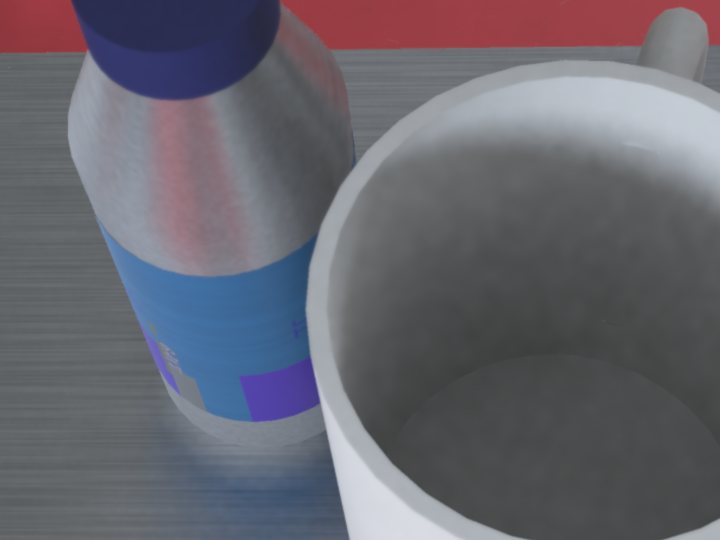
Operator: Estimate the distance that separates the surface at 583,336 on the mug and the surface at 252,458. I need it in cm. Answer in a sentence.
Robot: As the crow flies, the surface at 583,336 on the mug to the surface at 252,458 is 7 cm.
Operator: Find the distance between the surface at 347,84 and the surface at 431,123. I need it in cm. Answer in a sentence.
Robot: The vector from the surface at 347,84 to the surface at 431,123 has a length of 14 cm.
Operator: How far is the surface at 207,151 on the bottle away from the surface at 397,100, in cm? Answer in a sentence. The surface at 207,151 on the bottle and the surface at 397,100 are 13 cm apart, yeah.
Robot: From the surface at 207,151 on the bottle to the surface at 397,100 it is 13 cm.
